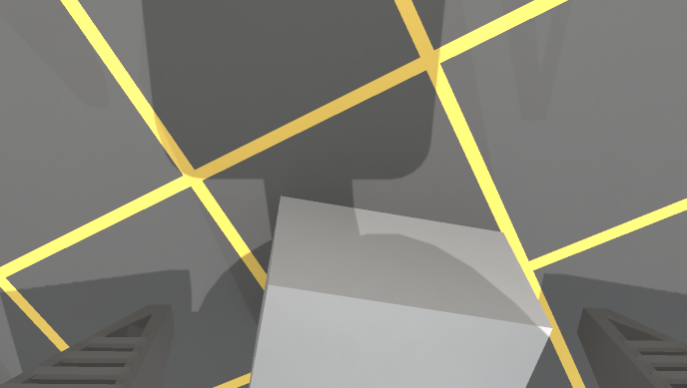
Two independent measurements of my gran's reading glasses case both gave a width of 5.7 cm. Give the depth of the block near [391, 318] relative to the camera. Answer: 8.4 cm.
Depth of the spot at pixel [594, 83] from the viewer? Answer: 9.6 cm.
